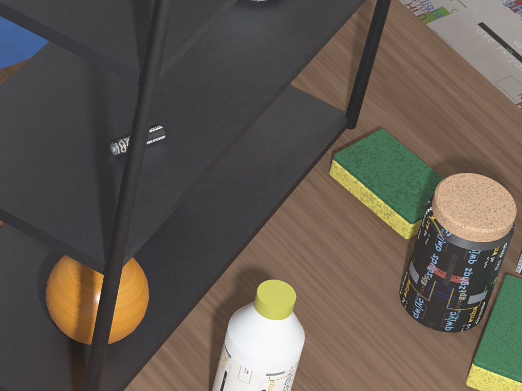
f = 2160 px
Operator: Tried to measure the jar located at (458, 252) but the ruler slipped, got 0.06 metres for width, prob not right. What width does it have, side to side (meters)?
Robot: 0.07 metres
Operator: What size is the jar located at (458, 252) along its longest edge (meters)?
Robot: 0.14 metres
